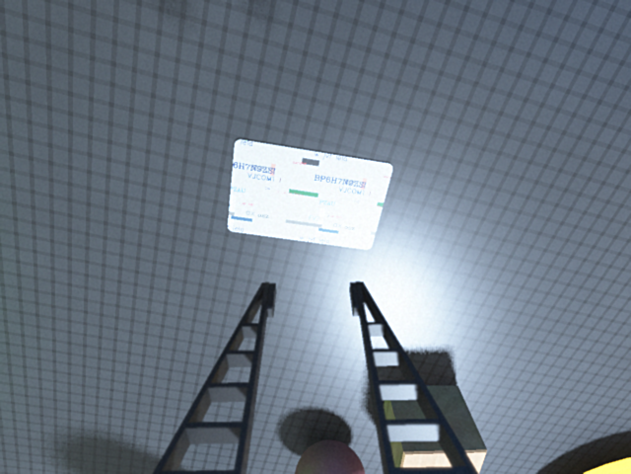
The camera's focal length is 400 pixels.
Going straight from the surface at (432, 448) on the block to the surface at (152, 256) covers 21cm.
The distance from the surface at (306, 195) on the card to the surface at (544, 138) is 13cm.
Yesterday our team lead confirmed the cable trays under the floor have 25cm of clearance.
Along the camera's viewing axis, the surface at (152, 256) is 24cm out.
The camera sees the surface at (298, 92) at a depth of 20cm.
